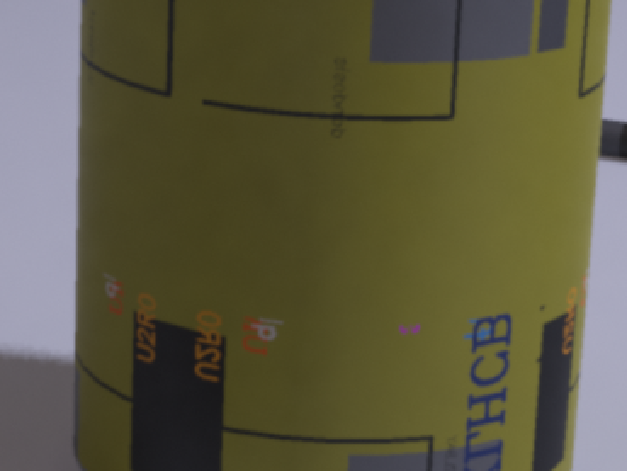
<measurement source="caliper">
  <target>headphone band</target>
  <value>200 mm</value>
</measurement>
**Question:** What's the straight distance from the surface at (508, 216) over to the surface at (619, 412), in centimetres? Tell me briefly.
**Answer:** ~7.5 cm

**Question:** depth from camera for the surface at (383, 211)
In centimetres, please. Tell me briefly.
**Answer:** 27 cm or so.

